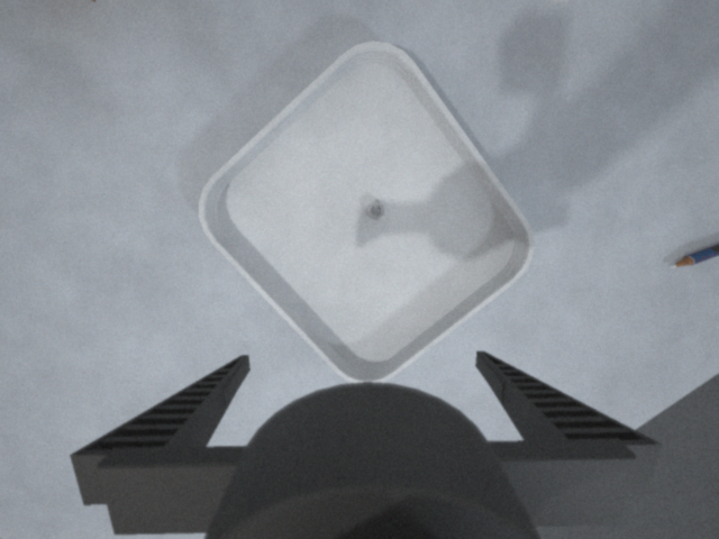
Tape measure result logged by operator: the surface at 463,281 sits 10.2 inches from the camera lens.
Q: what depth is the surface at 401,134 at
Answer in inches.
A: 9.2 inches.
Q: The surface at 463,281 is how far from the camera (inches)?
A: 10.2 inches.
